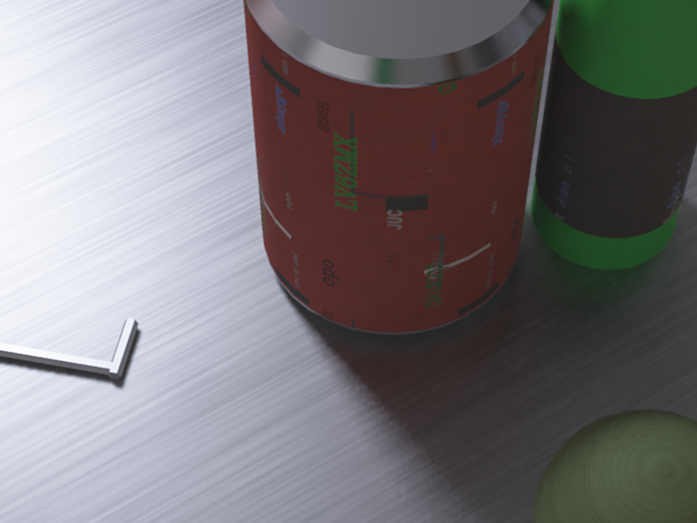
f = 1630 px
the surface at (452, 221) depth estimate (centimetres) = 41
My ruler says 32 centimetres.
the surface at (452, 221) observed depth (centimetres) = 32
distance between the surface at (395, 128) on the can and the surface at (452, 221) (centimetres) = 3
